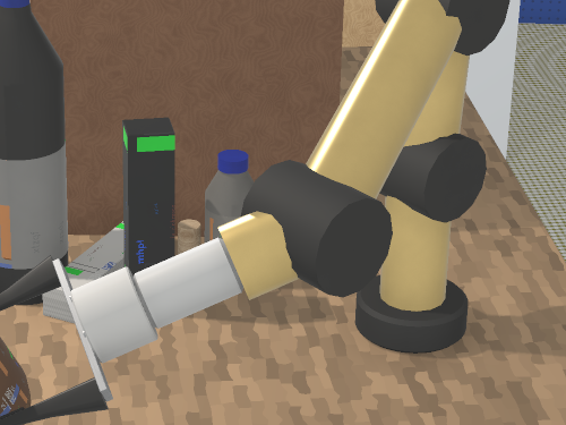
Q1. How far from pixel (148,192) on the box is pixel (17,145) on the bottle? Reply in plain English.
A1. Taking depth into account, pixel (17,145) on the bottle and pixel (148,192) on the box are 13 cm apart.

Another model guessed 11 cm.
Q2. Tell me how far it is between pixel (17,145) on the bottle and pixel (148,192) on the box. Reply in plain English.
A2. The vector from pixel (17,145) on the bottle to pixel (148,192) on the box has a length of 13 cm.

